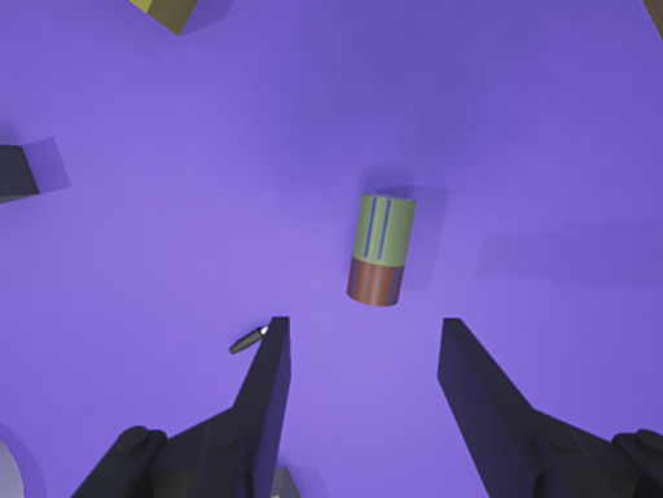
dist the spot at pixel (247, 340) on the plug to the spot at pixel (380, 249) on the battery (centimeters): 9.1
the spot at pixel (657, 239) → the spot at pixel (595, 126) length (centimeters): 6.4
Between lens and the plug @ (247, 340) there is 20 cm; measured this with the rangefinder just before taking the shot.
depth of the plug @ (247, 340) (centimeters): 20
